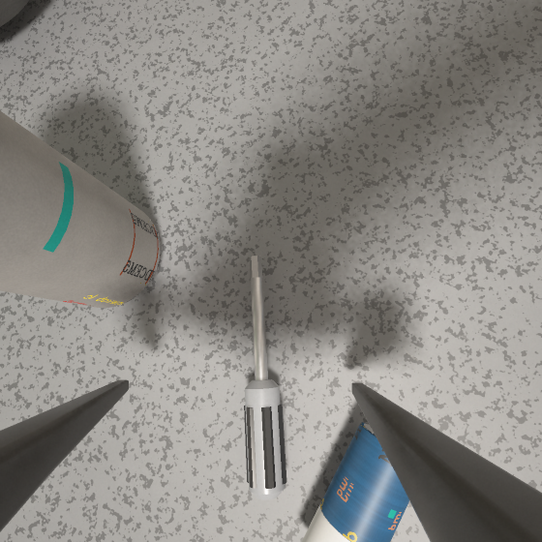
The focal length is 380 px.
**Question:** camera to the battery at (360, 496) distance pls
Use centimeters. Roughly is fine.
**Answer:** around 13cm

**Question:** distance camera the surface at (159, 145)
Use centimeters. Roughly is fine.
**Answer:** around 20cm

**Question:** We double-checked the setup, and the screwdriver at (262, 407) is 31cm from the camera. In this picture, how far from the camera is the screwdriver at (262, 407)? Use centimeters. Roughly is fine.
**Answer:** 31cm

